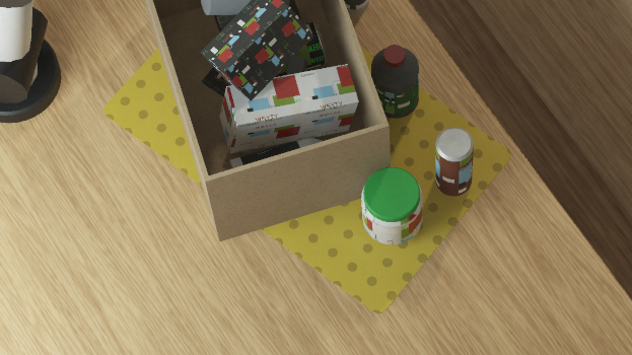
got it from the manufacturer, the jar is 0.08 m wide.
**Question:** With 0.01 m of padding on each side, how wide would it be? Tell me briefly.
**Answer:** That comes to 0.1 m.

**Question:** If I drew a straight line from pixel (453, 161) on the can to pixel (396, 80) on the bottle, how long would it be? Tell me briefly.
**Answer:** I get 0.15 m.

